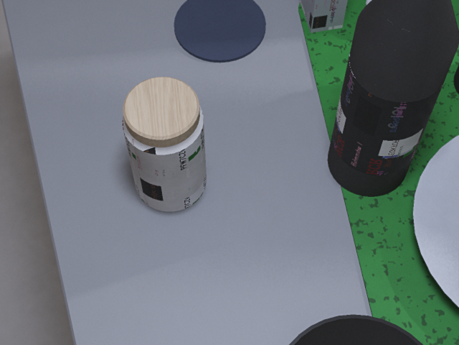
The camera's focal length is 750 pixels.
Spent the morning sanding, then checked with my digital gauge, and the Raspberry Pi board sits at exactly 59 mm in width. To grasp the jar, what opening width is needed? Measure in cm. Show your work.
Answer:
Depth ≈ 61.9 cm
Opposite edges: (127, 146), (204, 142)
Size in pixels = √((204 - 127)² + (146 - 142)²) = 77 px
Real size = depth · size in pixels / focal length = 61.9 · 77 / 750 = 6.4 cm
